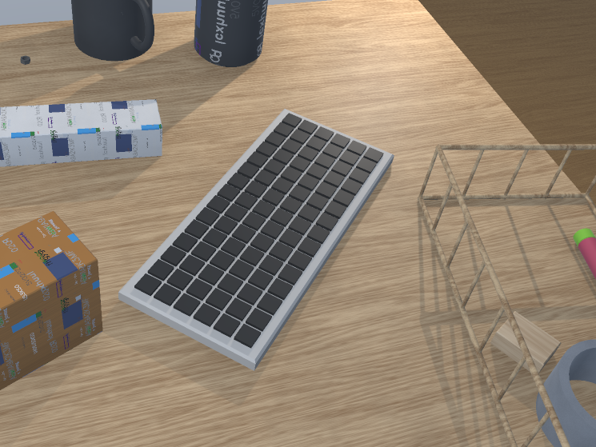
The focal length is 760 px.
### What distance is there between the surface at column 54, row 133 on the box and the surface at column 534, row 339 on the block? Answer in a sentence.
The direct distance between the surface at column 54, row 133 on the box and the surface at column 534, row 339 on the block works out to 0.468m.

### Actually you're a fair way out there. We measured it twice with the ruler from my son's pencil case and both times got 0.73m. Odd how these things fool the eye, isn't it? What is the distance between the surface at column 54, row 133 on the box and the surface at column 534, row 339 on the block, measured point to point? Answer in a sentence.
The Euclidean distance from the surface at column 54, row 133 on the box to the surface at column 534, row 339 on the block measures 0.73m.

